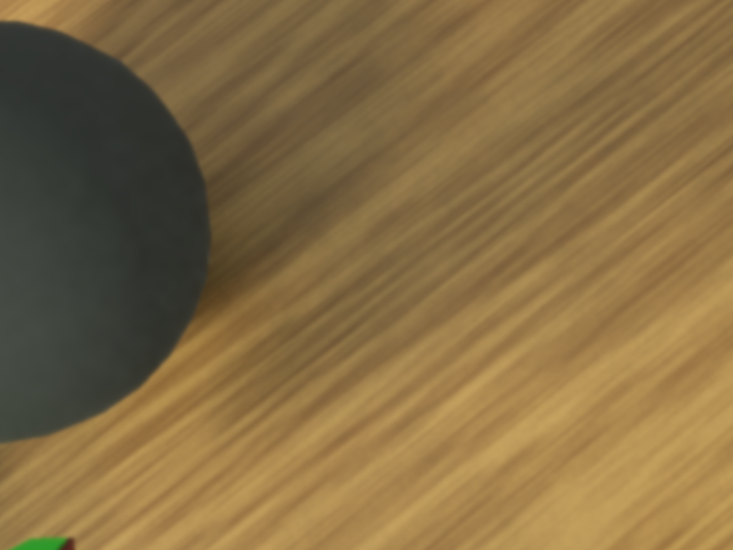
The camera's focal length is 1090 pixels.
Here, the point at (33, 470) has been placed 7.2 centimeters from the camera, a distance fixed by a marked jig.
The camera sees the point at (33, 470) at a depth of 7.2 centimeters.
